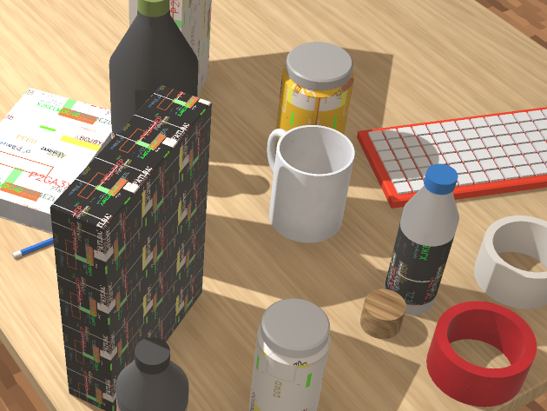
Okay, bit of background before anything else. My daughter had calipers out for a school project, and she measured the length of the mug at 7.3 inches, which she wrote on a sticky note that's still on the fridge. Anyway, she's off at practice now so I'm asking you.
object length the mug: 7.3 inches
